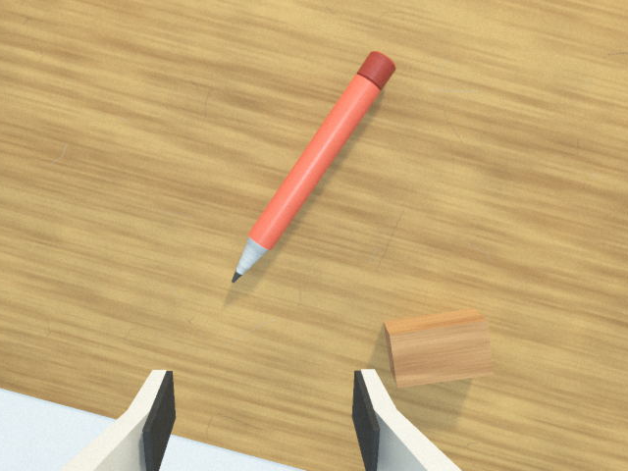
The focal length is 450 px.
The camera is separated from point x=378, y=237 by 21.8 cm.
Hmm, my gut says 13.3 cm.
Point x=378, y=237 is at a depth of 21.8 cm.
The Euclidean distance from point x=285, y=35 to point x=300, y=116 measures 3.6 cm.
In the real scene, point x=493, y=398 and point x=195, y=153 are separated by 19.1 cm, point to point.
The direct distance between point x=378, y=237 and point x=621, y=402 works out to 14.7 cm.
